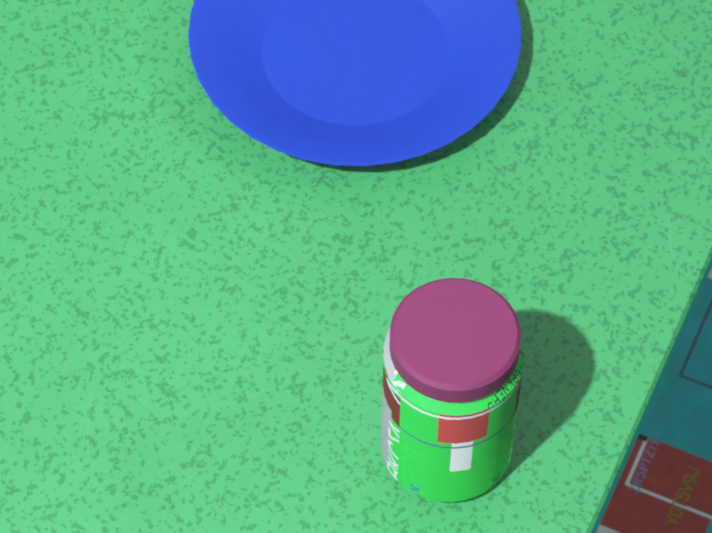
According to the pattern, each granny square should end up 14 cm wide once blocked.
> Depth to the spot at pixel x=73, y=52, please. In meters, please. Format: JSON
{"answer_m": 1.241}
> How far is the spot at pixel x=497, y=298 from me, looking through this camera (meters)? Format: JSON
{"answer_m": 1.023}
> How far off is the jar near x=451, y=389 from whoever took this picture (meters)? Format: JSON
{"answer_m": 0.999}
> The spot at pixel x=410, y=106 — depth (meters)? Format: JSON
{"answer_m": 1.217}
